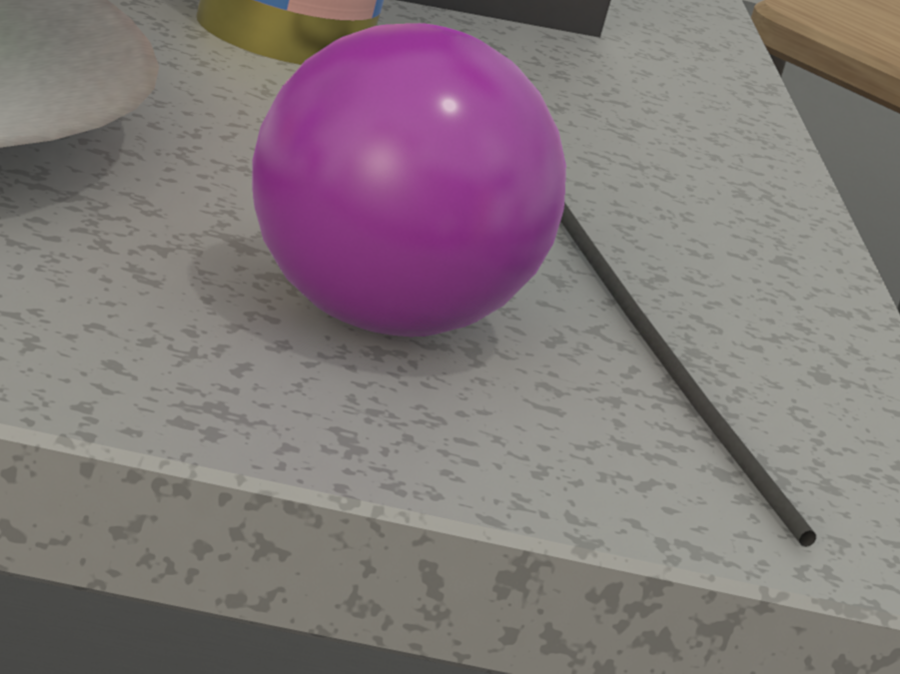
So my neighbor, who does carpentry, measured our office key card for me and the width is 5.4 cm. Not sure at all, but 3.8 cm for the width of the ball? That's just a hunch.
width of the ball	6.4 cm
